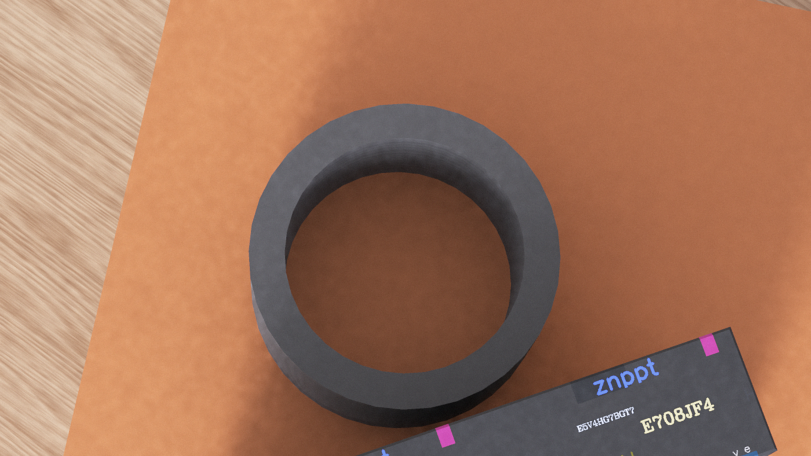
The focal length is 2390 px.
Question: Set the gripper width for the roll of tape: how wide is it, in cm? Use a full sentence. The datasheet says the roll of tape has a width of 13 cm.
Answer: The width across the roll of tape works out to 13 cm.

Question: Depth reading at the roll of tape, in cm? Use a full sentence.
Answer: Relative to the camera, the roll of tape sits at a depth of 103.5 cm.

